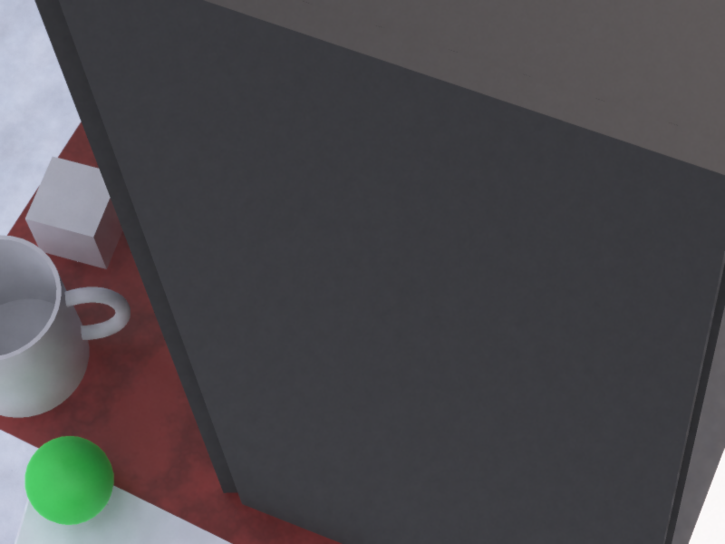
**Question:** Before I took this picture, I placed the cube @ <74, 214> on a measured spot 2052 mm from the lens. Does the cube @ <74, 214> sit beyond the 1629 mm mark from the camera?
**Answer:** yes

